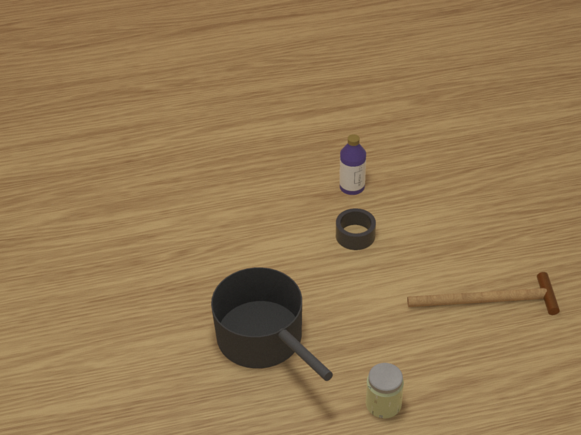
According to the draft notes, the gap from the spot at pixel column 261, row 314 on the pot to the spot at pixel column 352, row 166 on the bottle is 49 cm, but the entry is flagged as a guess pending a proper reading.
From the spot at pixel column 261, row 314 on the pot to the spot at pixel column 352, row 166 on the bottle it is 47 cm.
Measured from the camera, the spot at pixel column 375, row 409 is 202 cm away.
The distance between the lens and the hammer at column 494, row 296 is 224 cm.
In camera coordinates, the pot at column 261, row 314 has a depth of 225 cm.
